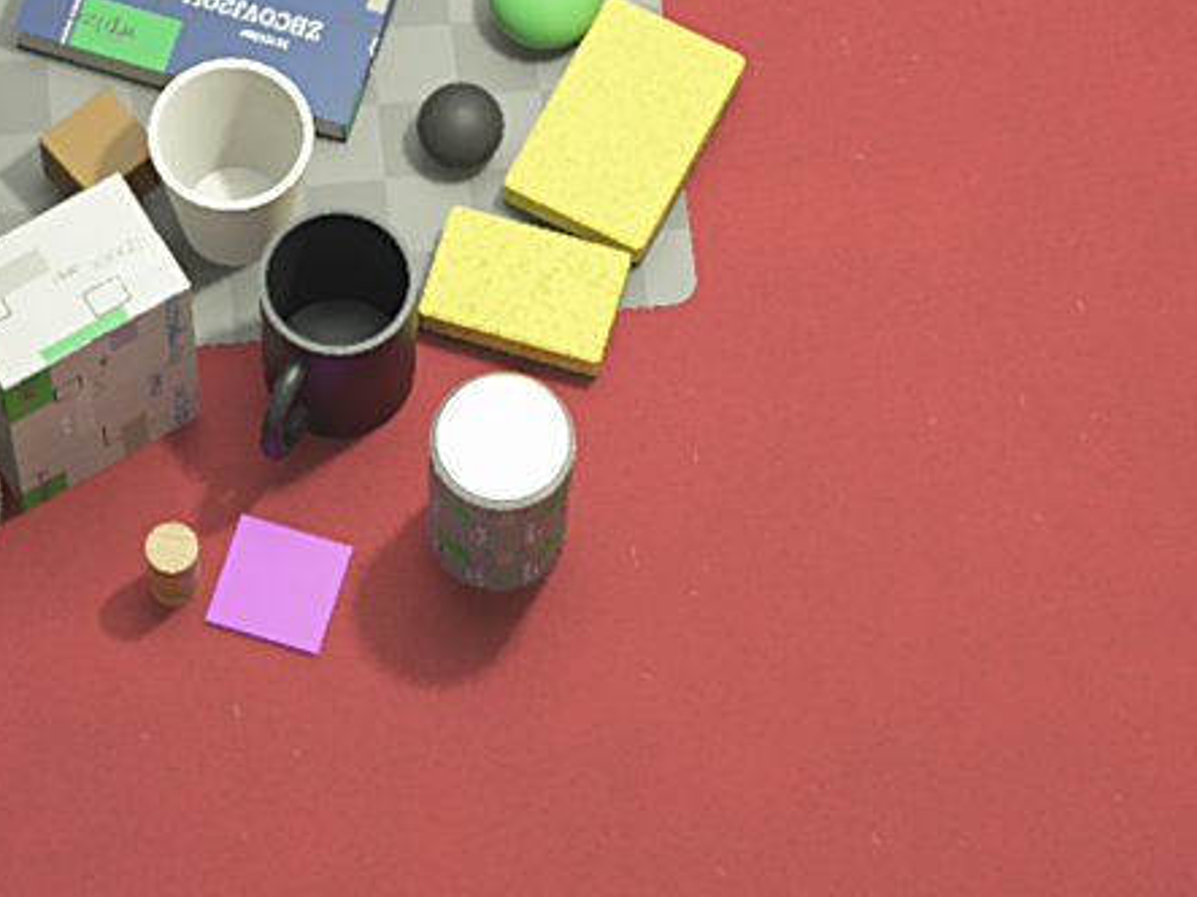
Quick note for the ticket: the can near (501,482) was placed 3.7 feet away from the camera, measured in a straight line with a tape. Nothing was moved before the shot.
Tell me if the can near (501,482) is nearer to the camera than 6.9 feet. Yep
